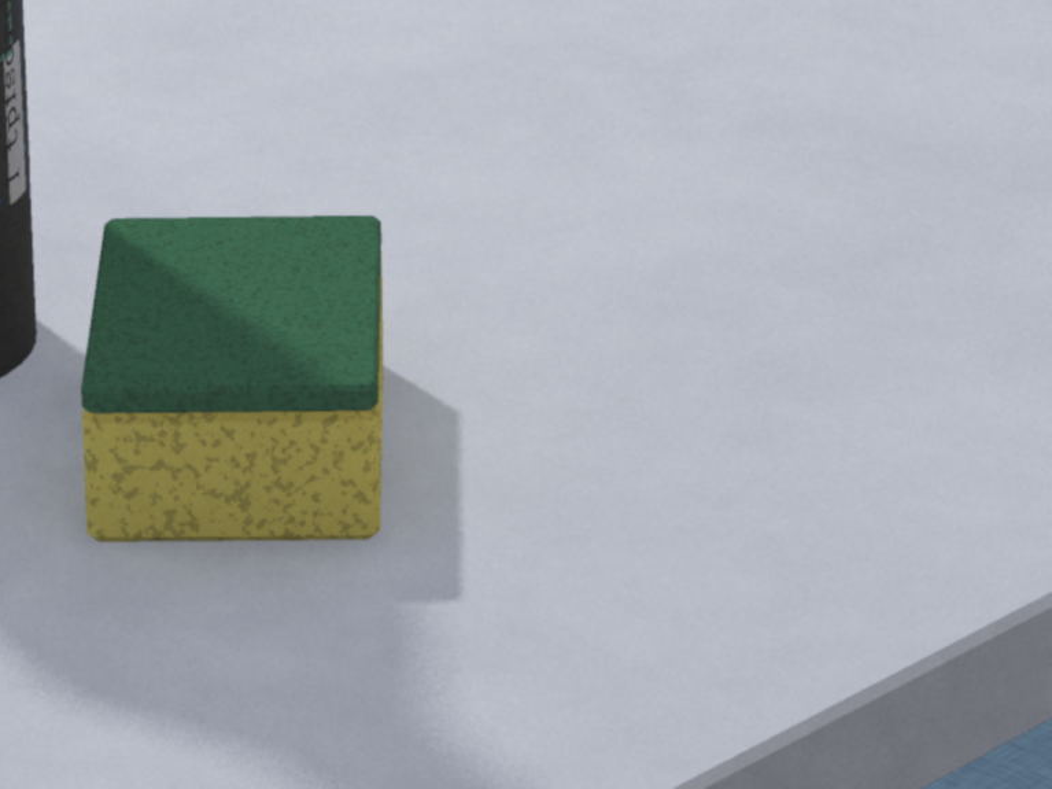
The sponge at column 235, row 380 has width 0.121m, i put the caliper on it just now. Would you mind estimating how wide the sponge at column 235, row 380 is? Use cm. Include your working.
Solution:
Real size ≈ 12.1 cm, as given
There's nothing to calculate: the width is 12.1 cm.
